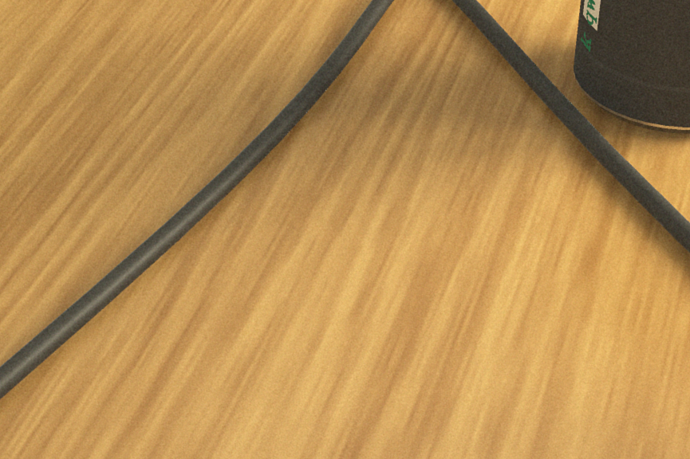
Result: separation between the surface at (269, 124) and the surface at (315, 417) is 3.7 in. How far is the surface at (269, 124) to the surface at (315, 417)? It comes to 3.7 in.
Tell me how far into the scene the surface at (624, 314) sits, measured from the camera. The depth is 13.3 in.
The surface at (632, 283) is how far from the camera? The camera is 13.6 in from the surface at (632, 283).
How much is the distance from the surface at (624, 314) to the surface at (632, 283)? I get 0.4 in.
